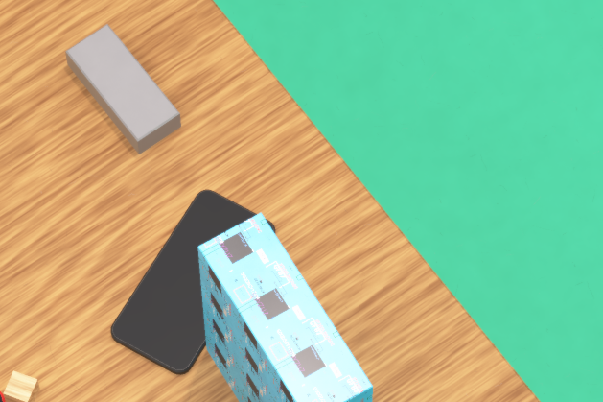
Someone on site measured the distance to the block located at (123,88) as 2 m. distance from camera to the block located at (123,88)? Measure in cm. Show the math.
Depth ≈ 200.0 cm (given)
No estimate is needed, so the answer is 200.0 cm.
